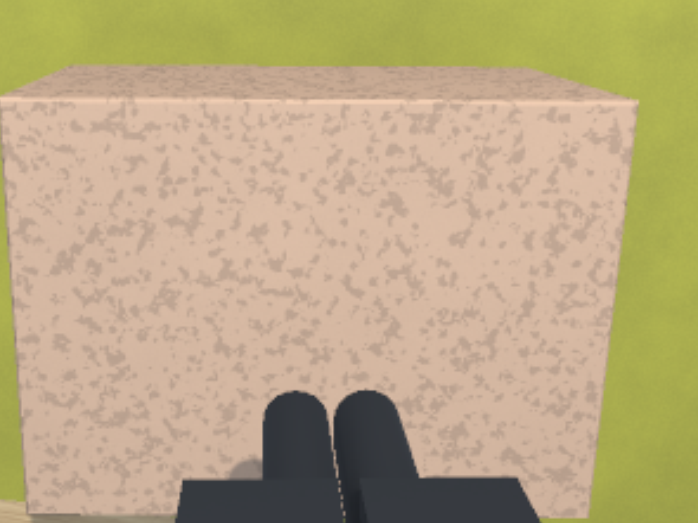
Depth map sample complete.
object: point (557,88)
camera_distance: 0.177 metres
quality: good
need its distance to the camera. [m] 0.177
